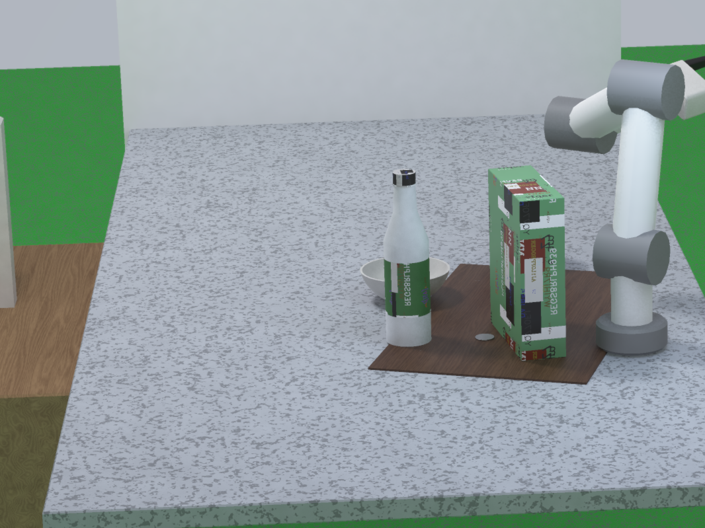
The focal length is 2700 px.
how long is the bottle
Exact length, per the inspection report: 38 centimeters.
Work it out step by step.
Physical size = 38.0 cm (as stated)
So the length is 38.0 cm.
